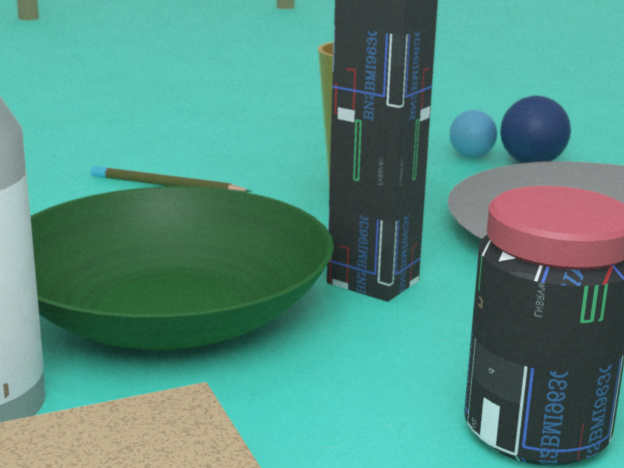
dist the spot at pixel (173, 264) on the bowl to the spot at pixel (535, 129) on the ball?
13.1 in

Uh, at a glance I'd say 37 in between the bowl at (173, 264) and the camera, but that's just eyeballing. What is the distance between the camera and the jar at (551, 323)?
15.6 in

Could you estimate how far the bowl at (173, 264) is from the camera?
23.7 in

